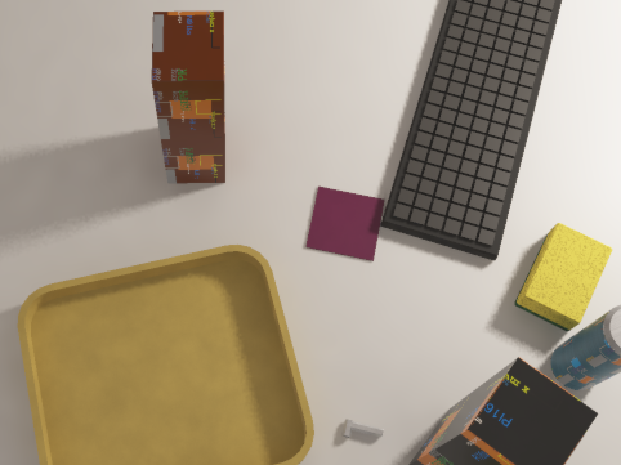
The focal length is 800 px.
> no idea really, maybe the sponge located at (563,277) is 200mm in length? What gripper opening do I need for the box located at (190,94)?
roughly 65mm
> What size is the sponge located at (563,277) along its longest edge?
roughly 102mm
